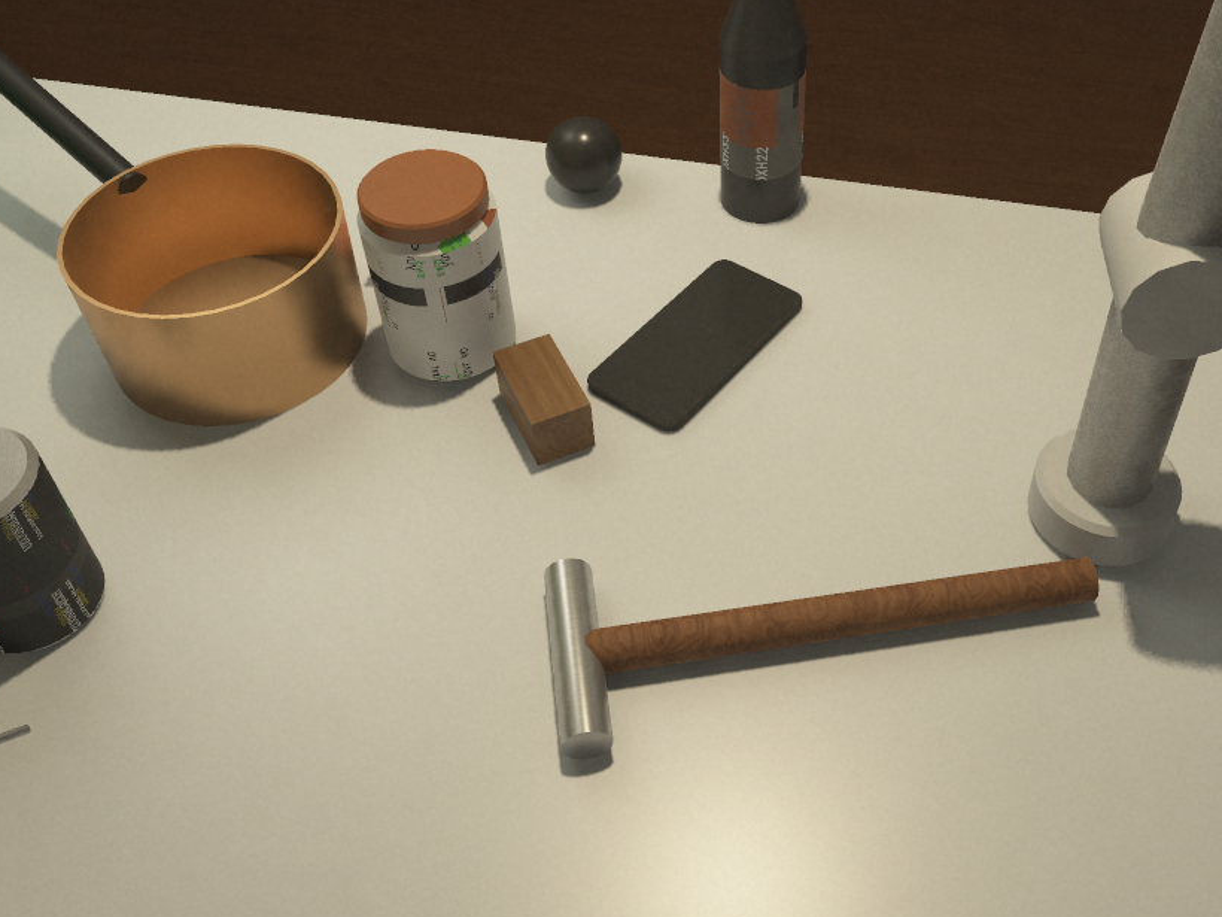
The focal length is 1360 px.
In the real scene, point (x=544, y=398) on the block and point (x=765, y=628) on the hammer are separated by 21 cm, point to point.
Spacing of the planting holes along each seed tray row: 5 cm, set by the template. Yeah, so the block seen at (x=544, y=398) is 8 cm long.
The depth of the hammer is 75 cm.
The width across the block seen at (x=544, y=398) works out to 5 cm.
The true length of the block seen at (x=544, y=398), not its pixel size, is 8 cm.
